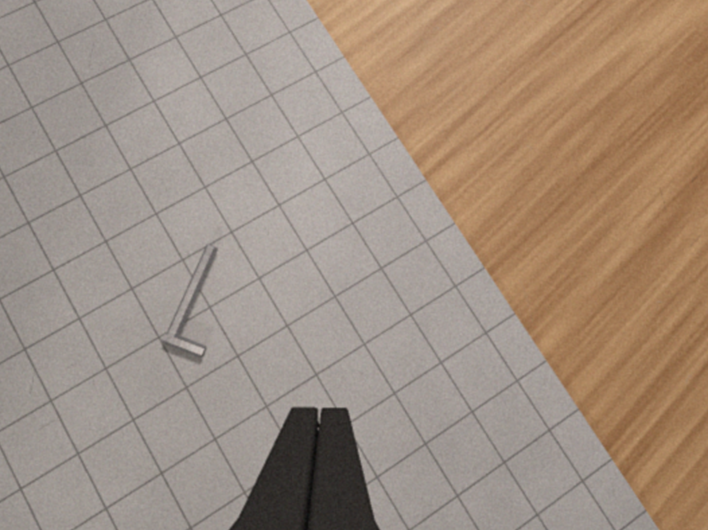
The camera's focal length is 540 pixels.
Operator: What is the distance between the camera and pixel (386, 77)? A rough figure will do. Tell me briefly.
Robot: Somewhere near 22 cm.
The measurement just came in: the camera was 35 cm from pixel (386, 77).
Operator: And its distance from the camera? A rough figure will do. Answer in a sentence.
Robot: No need to estimate: it's 35 cm.
